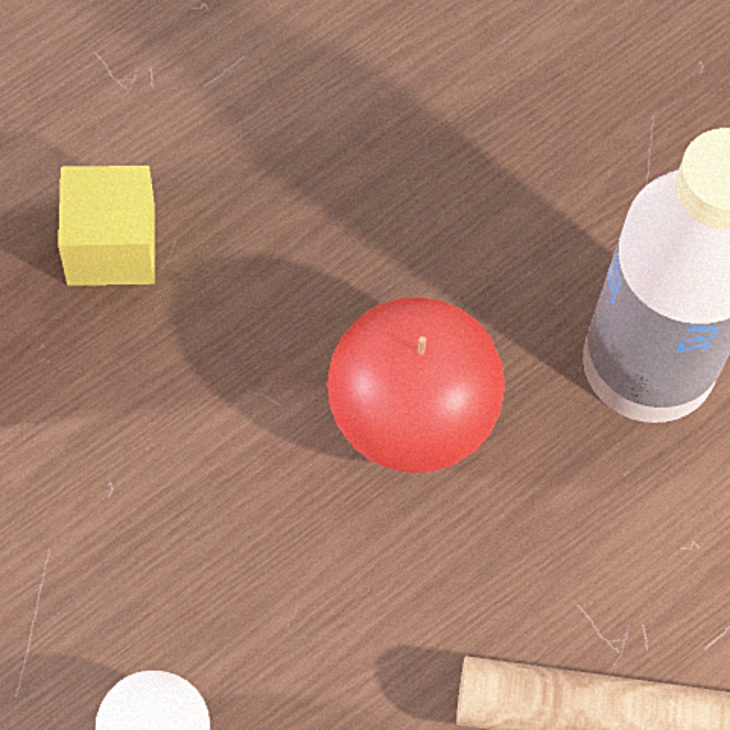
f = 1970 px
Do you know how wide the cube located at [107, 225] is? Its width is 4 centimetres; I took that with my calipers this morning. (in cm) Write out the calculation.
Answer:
Actual size = 4.0 cm (given)
No estimate is needed, so the answer is 4.0 cm.
